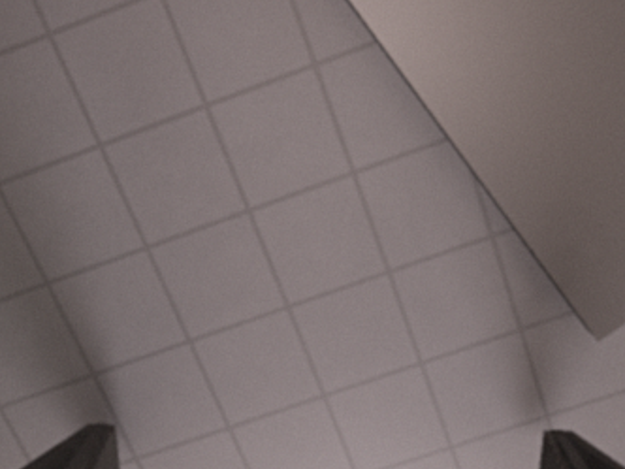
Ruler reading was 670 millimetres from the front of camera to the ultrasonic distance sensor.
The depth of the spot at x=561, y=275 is 127 millimetres.
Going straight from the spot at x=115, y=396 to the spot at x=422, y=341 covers 60 millimetres.
